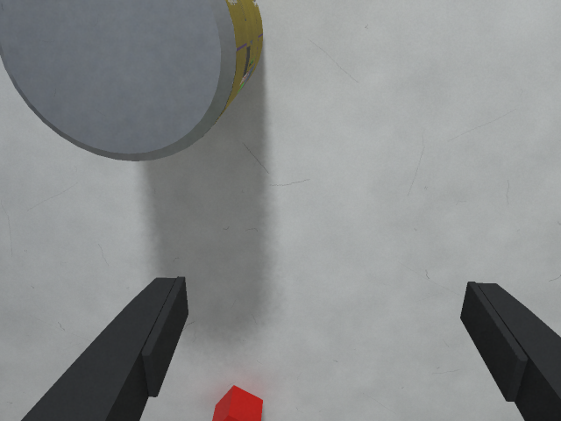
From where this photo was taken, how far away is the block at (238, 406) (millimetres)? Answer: Roughly 326 millimeters.
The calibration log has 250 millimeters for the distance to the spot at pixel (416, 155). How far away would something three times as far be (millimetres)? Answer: That comes to 750 millimeters.
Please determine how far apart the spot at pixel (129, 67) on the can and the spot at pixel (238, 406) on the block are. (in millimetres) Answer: Straight line: 268 millimeters.
